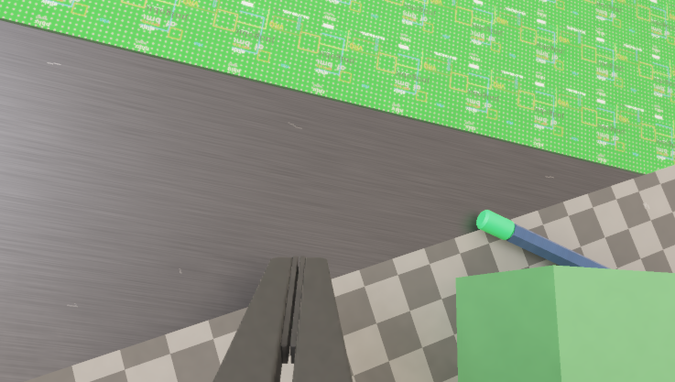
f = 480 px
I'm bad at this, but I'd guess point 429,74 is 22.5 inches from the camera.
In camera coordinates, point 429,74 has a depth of 44.9 inches.
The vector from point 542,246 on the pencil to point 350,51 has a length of 38.6 inches.
